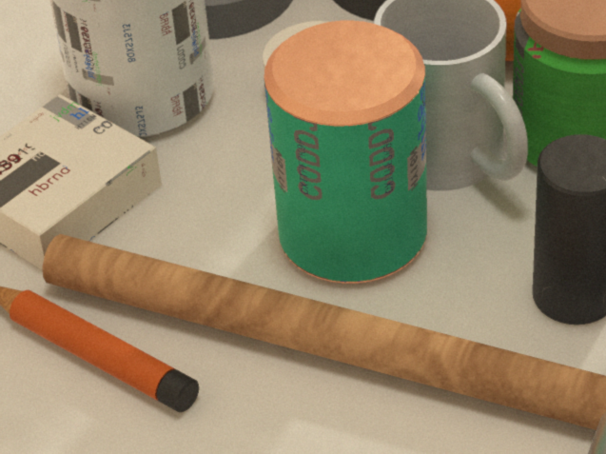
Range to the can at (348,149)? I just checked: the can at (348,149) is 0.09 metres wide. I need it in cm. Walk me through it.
True size = 9.0 cm (given)
Endpoints: (271, 153), (426, 150)
Size in the image = √((426 − 271)² + (153 − 150)²) = 155 px
Focal length ≈ 1820 px
Depth = focal length × true size ÷ size in the image = 1820 × 9.0 ÷ 155 = 105.7 cm
